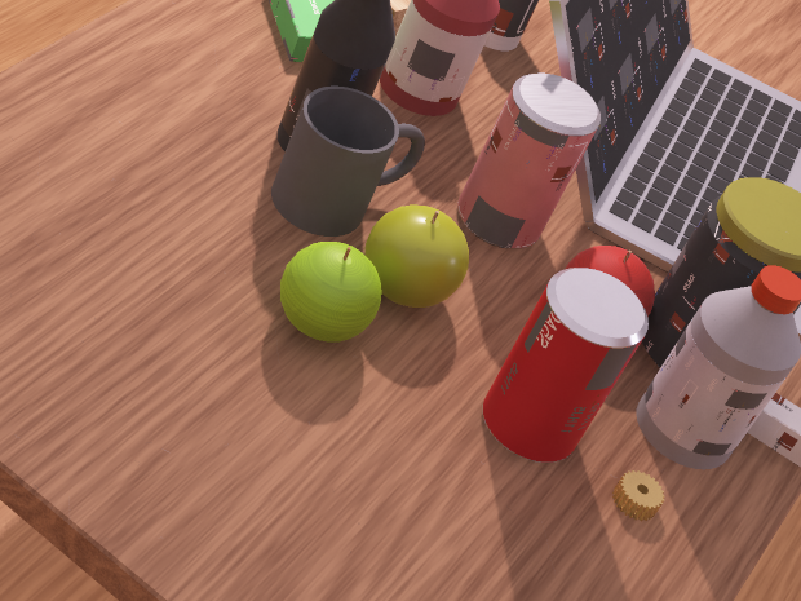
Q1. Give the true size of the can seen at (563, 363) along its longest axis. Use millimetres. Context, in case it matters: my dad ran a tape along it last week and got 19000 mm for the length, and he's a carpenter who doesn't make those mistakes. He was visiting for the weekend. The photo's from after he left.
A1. That 19000 mm doesn't fit this picture. I'd estimate 131 mm.

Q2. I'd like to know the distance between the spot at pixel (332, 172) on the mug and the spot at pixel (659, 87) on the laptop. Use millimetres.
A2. 389 mm

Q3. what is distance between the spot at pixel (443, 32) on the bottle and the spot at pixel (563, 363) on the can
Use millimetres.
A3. 343 mm

